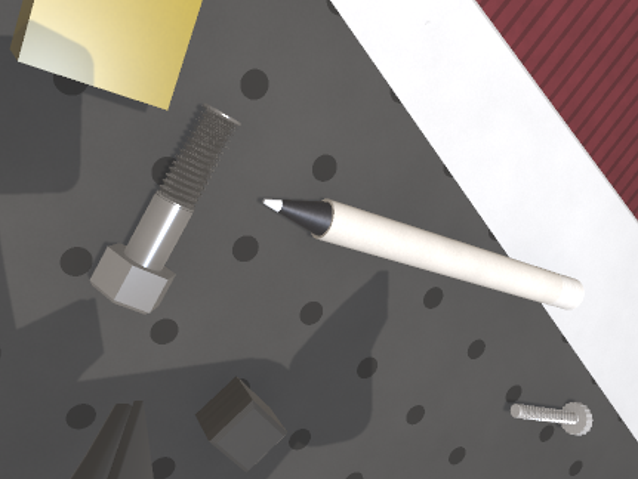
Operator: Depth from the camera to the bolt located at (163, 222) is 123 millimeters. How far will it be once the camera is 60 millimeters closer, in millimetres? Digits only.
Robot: 63
